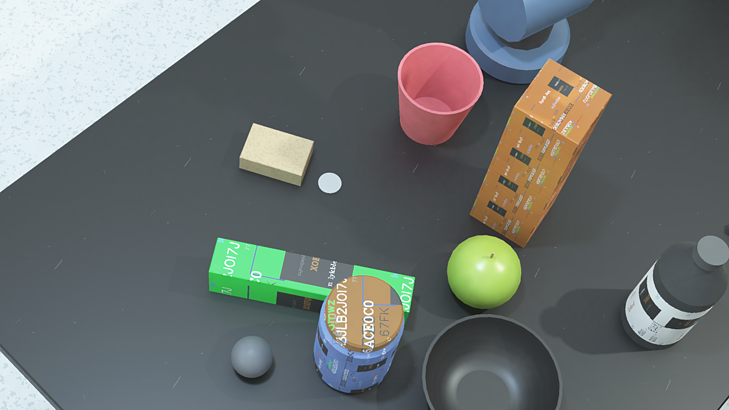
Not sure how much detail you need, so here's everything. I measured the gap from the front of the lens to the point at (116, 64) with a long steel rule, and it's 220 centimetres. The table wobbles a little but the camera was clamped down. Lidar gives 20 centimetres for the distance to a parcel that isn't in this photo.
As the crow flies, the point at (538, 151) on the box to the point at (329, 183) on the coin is 26 centimetres.
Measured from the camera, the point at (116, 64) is 220 centimetres away.
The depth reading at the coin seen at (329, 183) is 121 centimetres.
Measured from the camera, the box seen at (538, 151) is 106 centimetres away.
